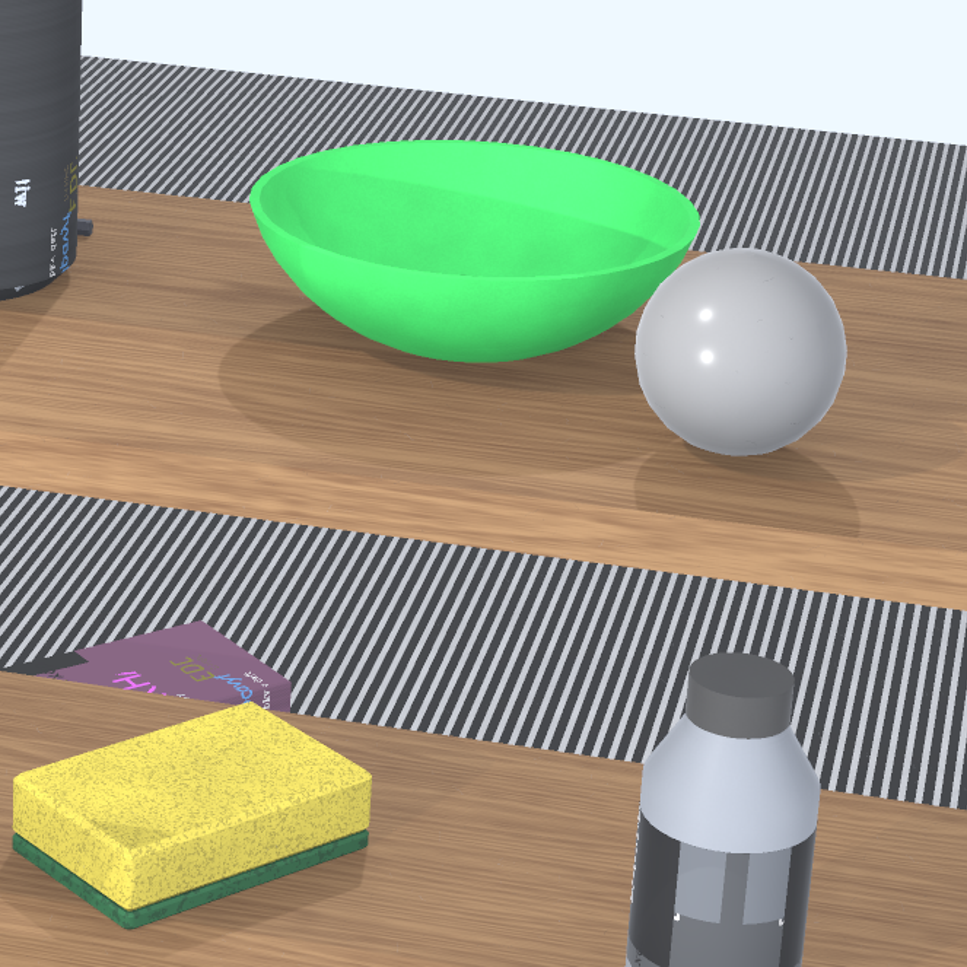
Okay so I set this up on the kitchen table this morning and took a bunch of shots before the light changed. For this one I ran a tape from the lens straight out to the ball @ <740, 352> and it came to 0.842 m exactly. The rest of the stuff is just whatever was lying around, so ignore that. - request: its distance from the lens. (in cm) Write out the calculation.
Depth = 84.2 cm, as given
There's nothing to calculate: the depth is 84.2 cm.
